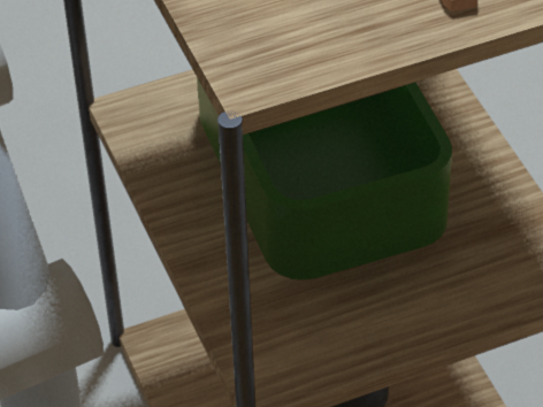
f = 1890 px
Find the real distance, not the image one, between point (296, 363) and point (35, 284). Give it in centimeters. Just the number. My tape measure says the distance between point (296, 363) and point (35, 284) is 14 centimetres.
14
